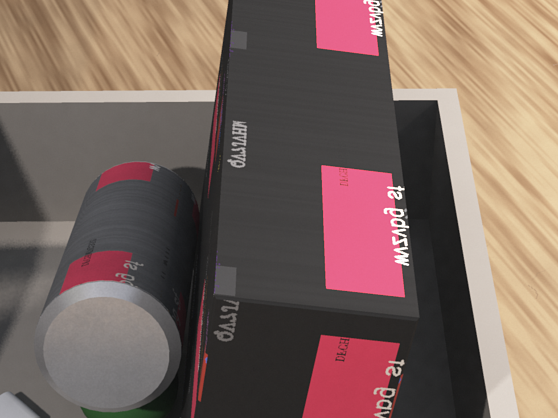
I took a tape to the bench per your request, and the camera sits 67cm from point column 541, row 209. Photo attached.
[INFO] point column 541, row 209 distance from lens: 67cm
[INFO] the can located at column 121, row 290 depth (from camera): 46cm
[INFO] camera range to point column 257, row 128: 44cm
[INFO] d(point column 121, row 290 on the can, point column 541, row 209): 29cm
